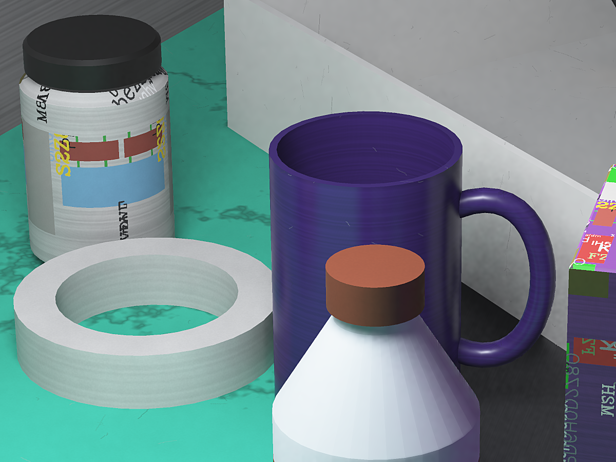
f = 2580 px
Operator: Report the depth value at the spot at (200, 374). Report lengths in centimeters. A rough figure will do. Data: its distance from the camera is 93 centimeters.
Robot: 93 centimeters
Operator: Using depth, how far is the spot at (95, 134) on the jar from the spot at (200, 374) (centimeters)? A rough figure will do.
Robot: 12 centimeters
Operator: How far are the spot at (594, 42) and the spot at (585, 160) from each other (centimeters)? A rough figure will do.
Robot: 14 centimeters
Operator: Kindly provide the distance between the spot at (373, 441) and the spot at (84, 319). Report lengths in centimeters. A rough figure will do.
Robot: 32 centimeters
